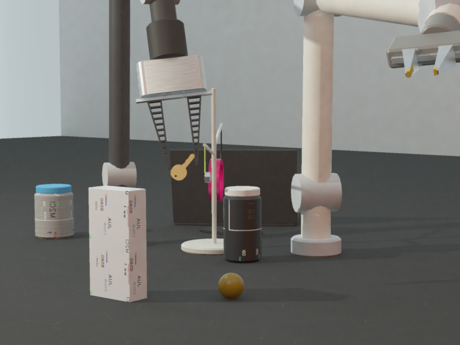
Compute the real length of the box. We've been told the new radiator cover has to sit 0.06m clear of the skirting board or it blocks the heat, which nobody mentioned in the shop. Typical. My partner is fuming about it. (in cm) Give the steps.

Depth ≈ 160.7 cm
Endpoints: (117, 186), (118, 300)
Apparent span = √((118 - 117)² + (300 - 186)²) = 114 px
Focal length ≈ 990 px
Actual span = depth × apparent span / focal length = 160.7 × 114 / 990 = 18.5 cm
